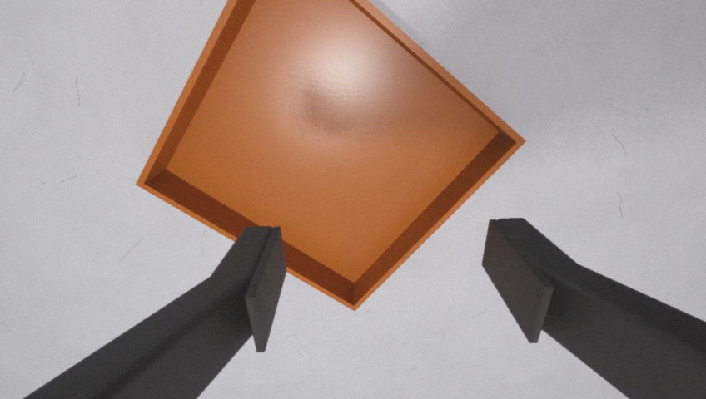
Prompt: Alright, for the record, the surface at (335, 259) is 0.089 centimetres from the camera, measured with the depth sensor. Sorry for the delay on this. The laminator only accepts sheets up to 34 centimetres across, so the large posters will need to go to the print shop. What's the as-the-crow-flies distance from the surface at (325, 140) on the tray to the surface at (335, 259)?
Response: 10.3 centimetres

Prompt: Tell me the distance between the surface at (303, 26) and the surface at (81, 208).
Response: 22.6 centimetres

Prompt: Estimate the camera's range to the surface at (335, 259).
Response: I think there's been a mix-up: it looks like 27.3 centimetres, not 0.089 centimetres.

